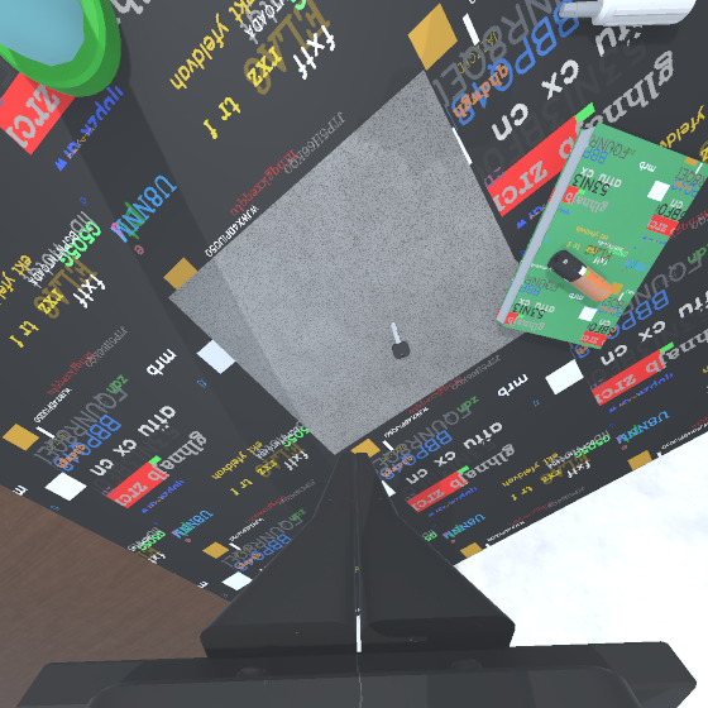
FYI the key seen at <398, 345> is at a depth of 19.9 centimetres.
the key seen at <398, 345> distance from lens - 19.9 centimetres
